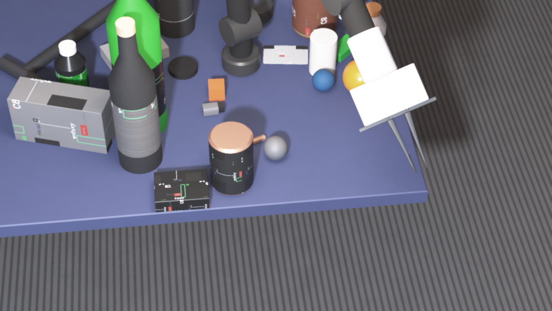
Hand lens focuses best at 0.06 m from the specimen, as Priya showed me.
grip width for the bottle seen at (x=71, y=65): 0.06 m
